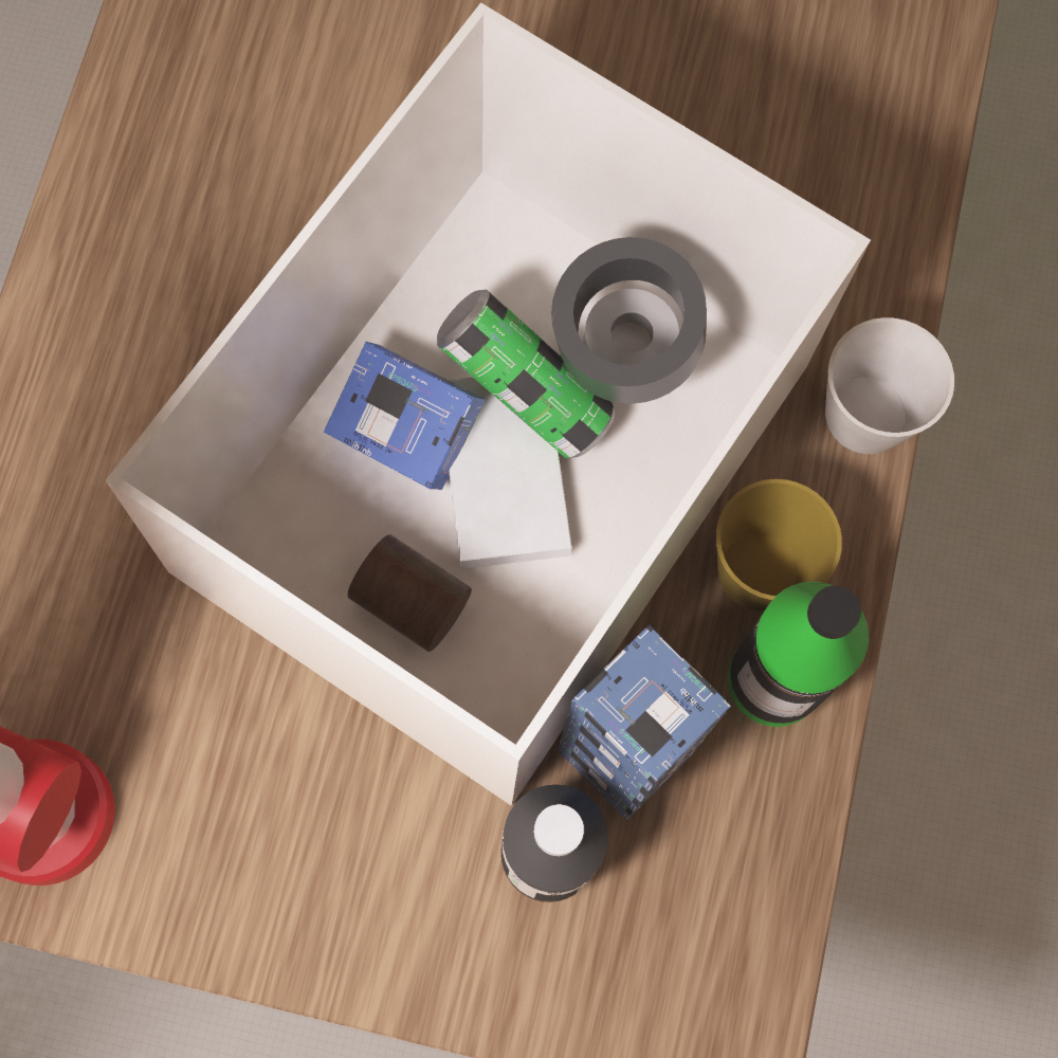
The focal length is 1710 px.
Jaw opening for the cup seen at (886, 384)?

Approximately 0.09 meters.

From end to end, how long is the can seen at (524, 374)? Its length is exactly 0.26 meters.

0.26 meters.

